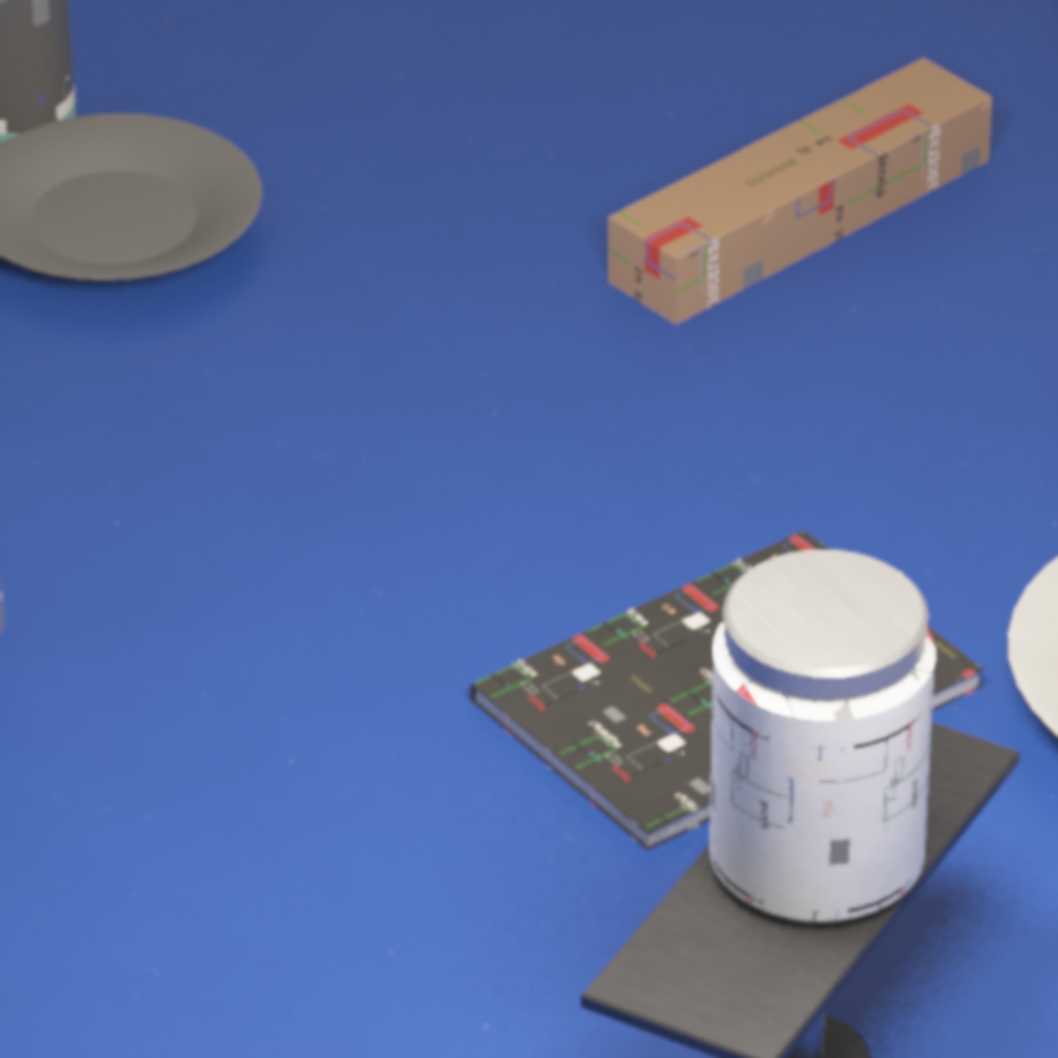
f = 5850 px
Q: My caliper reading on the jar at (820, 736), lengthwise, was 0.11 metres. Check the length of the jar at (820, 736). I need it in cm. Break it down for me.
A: Physical size ≈ 11.0 cm (as stated)
No estimate is needed, so the answer is 11.0 cm.
